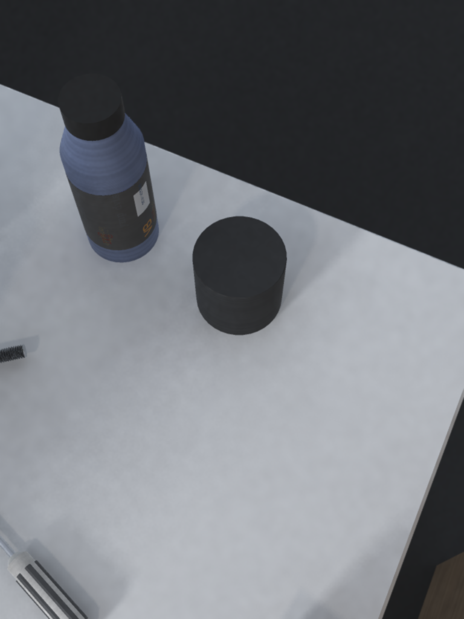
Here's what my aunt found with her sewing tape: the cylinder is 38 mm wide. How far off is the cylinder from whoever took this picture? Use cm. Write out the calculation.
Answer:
True size = 3.8 cm (given)
Edge pixels: (194, 275), (284, 275)
Size in the image = 284 - 194 = 90 px
Focal length: about 760 px
Distance from the camera = focal length * true size / size in the image = 760 * 3.8 / 90 = 32.1 cm
